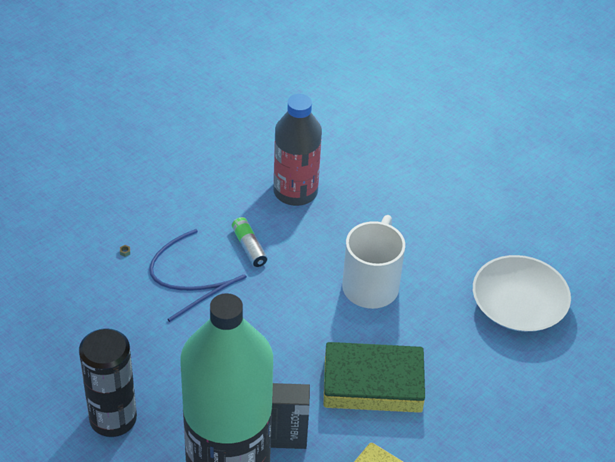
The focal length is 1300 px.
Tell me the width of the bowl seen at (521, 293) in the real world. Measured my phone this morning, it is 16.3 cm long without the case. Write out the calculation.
Depth ≈ 156.9 cm
Endpoints: (473, 283), (570, 303)
Apparent size = √((570 − 473)² + (303 − 283)²) = 99 px
Real size = depth × apparent size / focal length = 156.9 × 99 / 1300 = 11.9 cm
